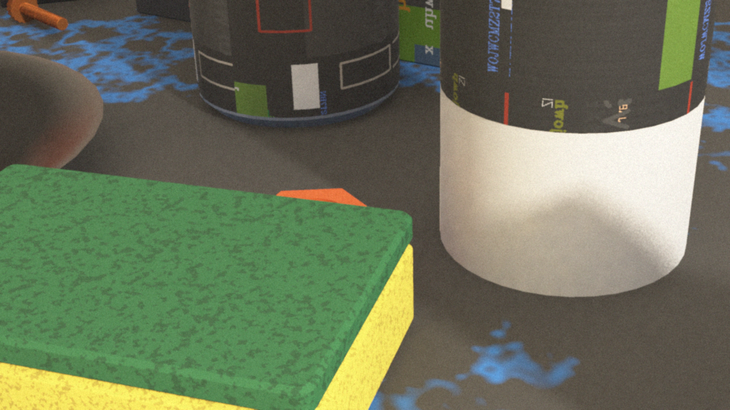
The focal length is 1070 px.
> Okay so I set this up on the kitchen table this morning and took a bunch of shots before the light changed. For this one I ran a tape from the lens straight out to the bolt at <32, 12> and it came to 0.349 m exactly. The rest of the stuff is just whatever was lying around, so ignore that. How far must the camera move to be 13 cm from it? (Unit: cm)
21.9
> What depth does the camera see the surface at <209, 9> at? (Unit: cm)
26.5
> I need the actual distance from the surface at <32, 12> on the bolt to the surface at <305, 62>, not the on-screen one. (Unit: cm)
13.1
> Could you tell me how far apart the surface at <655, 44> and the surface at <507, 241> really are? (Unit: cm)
4.5
